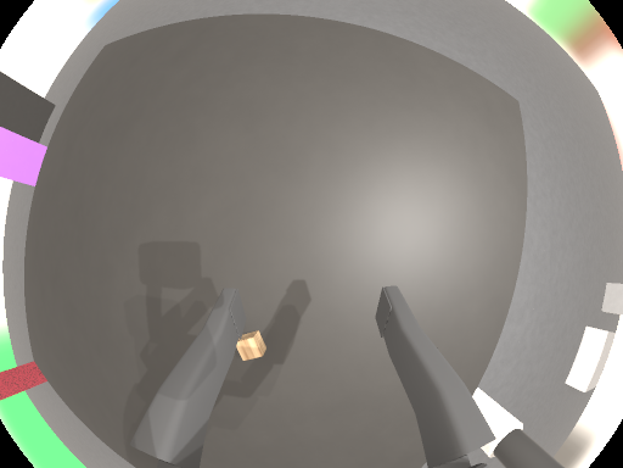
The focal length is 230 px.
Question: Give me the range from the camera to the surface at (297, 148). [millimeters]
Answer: Around 234 mm

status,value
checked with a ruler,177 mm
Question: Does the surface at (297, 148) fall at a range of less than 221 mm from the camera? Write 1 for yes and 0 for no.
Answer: 1

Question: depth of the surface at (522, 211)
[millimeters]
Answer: Around 168 mm

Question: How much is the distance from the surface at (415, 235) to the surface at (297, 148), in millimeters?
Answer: Around 120 mm

